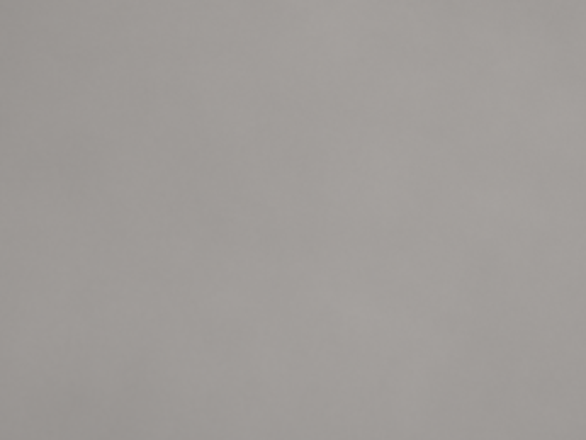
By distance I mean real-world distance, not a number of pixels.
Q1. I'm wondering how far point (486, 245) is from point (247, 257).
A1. About 5.6 cm.

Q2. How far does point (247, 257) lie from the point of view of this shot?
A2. About 18.5 cm.

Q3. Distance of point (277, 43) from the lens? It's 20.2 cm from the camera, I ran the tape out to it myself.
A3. 20.2 cm.

